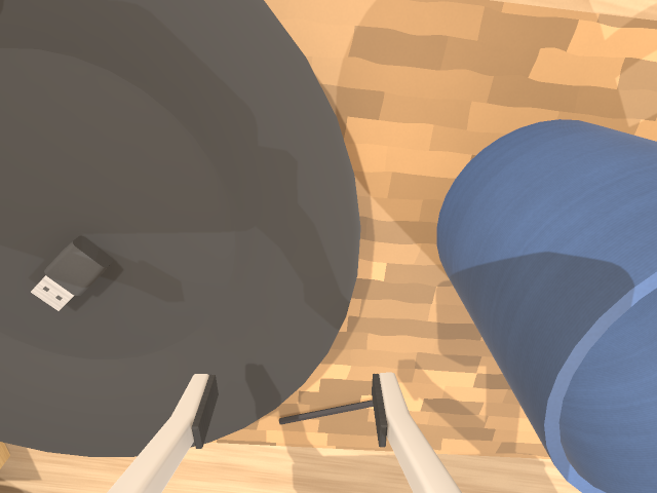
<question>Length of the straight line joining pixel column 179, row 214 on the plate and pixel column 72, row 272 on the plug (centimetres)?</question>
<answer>4.4</answer>
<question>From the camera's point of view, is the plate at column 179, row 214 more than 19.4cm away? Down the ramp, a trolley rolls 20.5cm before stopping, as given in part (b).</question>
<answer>No</answer>
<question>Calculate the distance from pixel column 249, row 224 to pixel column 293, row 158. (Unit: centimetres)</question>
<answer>3.1</answer>
